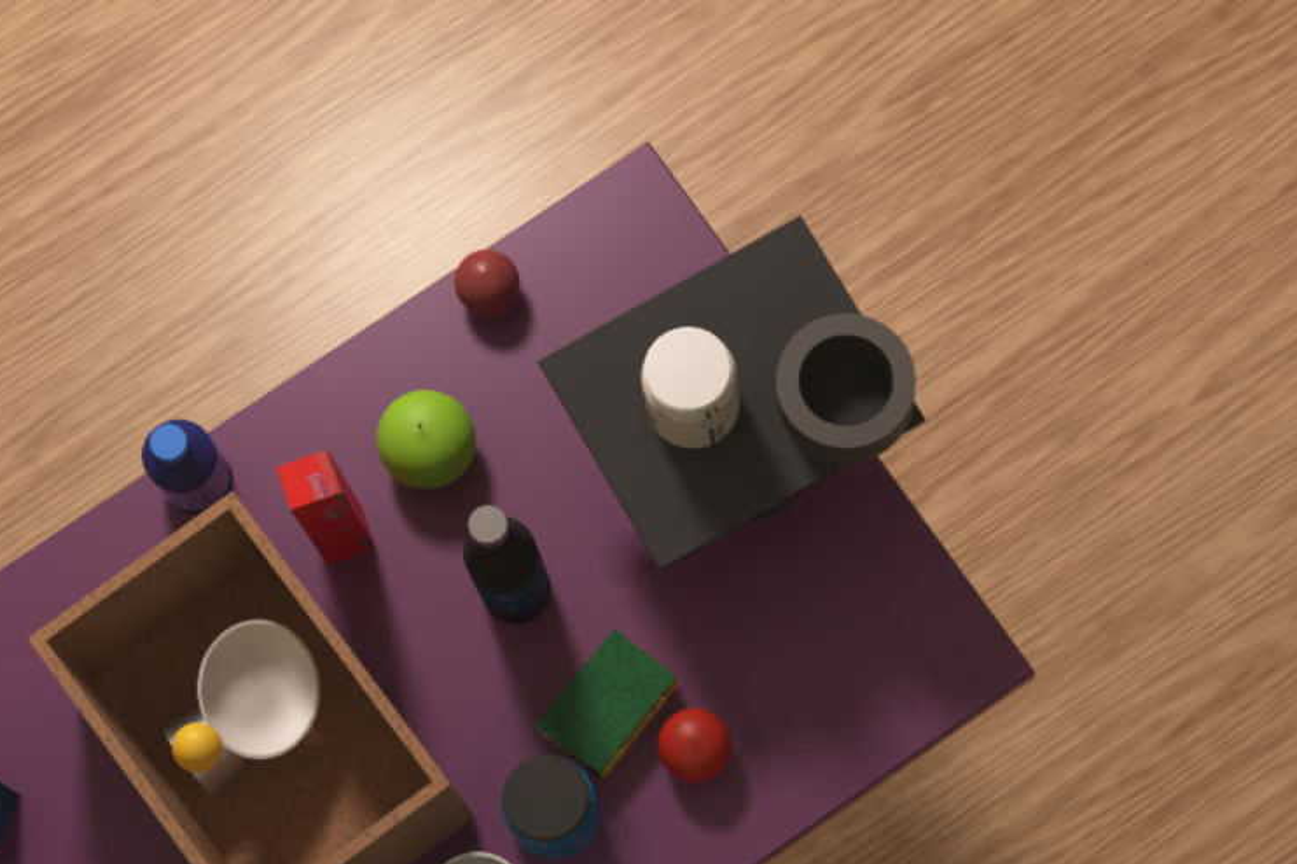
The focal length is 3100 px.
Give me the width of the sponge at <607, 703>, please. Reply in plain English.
7 centimeters, roughly.
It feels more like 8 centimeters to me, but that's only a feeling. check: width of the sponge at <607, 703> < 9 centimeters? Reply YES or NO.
YES
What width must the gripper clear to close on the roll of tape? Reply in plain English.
11 centimeters or so.
